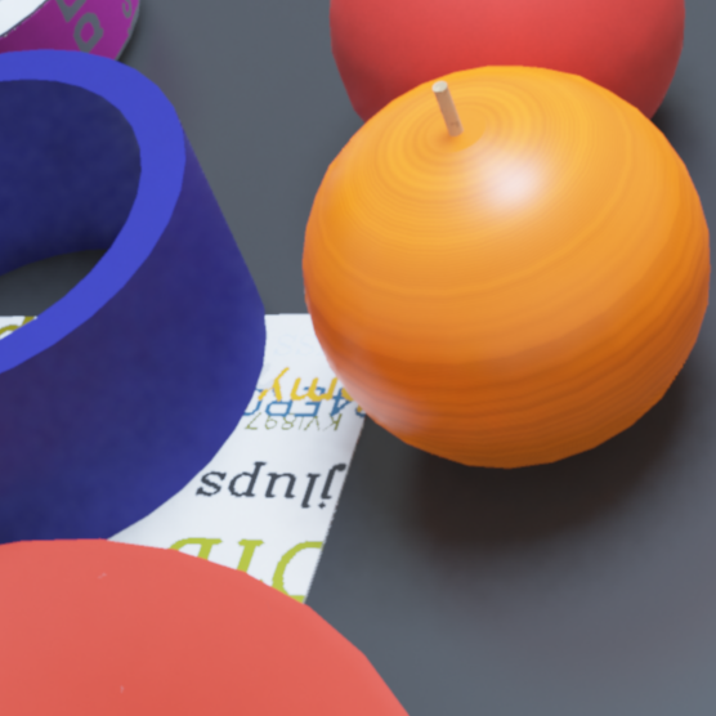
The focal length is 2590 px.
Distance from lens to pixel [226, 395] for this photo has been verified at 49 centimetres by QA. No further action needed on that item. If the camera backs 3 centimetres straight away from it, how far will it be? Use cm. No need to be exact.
52 centimetres
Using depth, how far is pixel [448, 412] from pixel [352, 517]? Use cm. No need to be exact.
Approx. 5 centimetres
